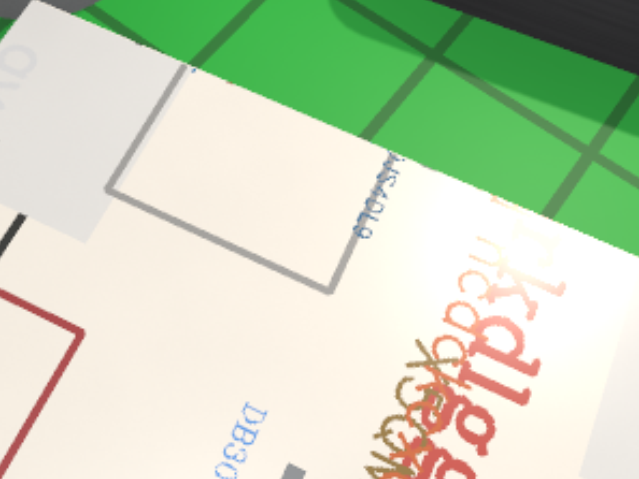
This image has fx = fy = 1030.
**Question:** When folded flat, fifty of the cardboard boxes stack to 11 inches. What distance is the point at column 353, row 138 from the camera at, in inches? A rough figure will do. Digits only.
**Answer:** 9

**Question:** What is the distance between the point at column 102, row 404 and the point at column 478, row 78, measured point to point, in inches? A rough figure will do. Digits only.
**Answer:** 6

